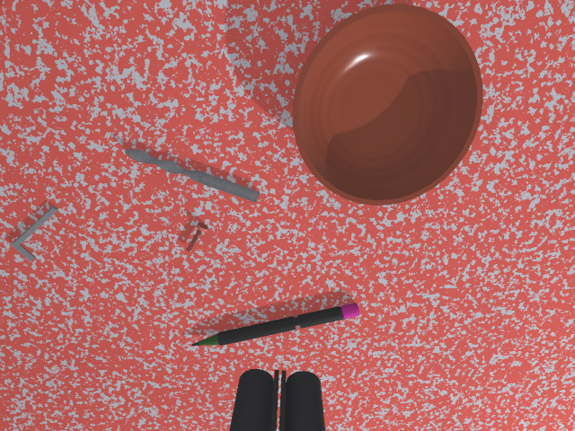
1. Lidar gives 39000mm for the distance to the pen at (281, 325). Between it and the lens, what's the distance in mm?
I think there's been a mix-up: it looks like 228mm, not 39000mm.
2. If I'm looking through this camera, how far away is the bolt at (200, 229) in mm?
around 205mm
